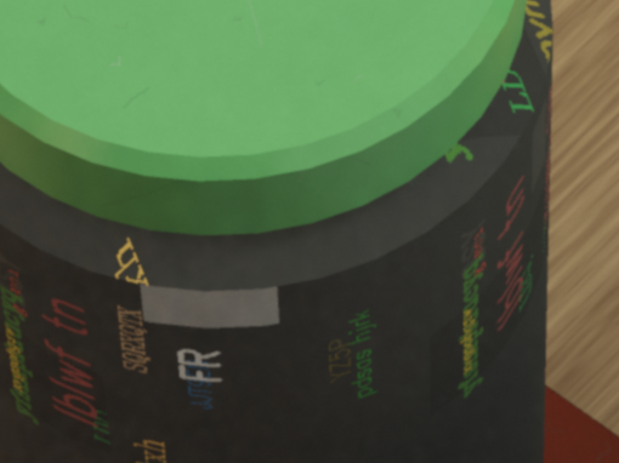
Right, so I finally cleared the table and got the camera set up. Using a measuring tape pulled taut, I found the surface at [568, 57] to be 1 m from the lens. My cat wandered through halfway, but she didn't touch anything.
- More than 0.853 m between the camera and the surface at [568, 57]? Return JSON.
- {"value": true}
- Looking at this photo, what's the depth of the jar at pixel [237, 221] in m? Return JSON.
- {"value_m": 0.786}
